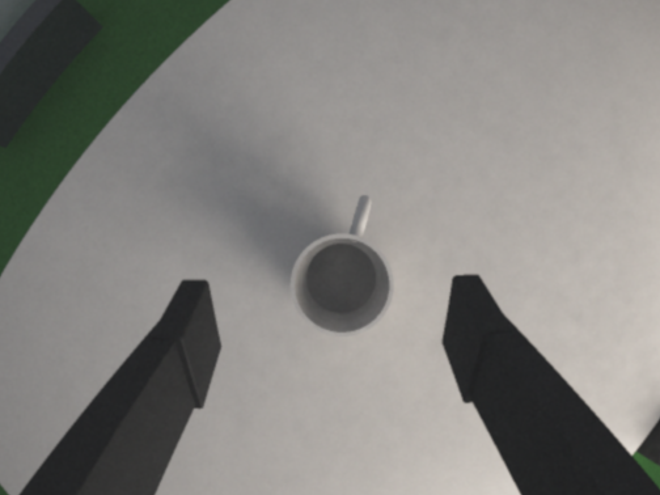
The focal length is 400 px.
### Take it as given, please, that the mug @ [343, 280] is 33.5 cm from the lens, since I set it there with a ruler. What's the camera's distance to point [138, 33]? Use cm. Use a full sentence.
The camera sees point [138, 33] at a depth of 106.4 cm.

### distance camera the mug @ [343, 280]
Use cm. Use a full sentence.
The mug @ [343, 280] sits 33.5 cm from the camera.

